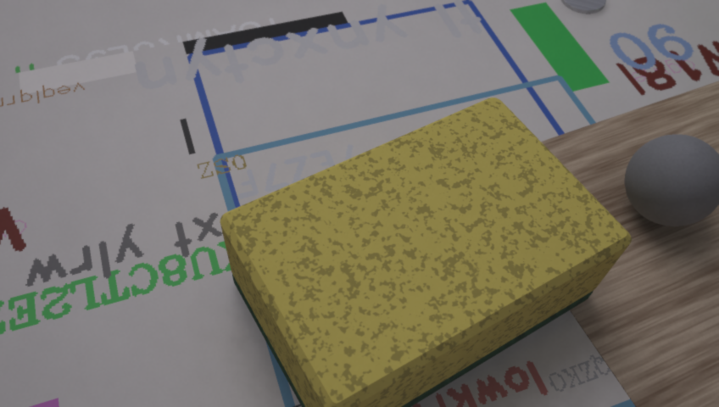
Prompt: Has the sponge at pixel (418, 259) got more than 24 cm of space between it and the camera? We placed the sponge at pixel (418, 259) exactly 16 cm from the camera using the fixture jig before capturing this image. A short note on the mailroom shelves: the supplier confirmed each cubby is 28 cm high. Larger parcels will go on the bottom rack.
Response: nope

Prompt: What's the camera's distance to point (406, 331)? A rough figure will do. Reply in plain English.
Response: Seen from the camera, point (406, 331) lies at a depth of 15 cm.

